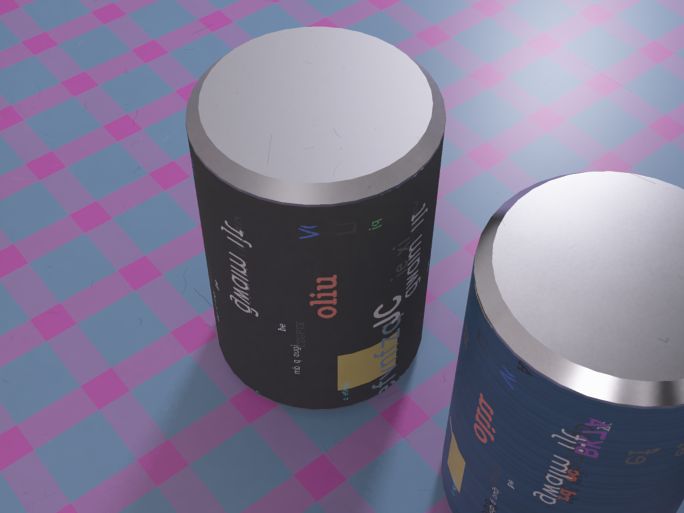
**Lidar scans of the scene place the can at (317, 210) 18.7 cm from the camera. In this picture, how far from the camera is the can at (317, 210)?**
Using the given value, 18.7 cm.

